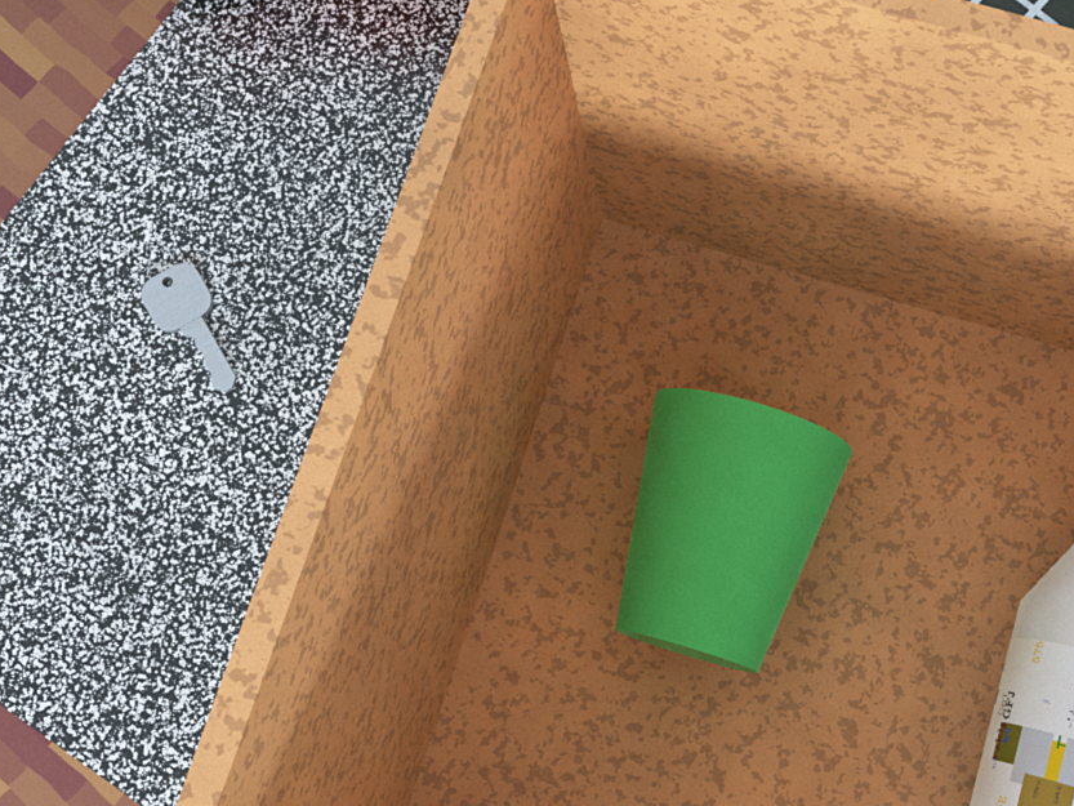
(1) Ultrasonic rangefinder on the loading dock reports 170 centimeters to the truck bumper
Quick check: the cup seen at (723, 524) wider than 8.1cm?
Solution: no
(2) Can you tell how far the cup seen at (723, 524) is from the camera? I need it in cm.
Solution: 49.8cm
